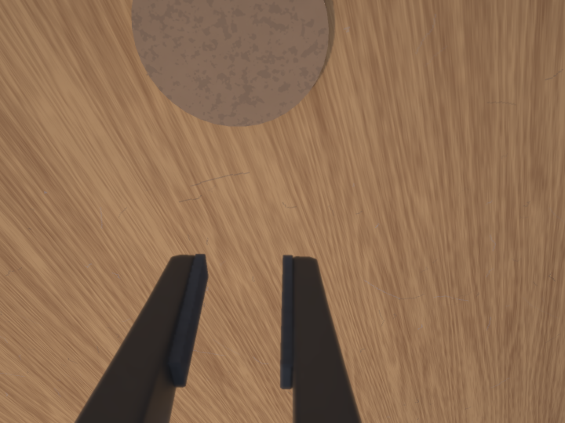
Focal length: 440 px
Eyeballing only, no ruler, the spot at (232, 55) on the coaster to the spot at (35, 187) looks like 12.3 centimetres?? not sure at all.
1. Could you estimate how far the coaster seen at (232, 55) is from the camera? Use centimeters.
21.2
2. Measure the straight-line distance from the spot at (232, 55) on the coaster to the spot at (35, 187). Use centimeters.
15
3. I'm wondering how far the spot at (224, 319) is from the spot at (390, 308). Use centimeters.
12.6
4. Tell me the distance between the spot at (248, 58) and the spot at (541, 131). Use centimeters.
16
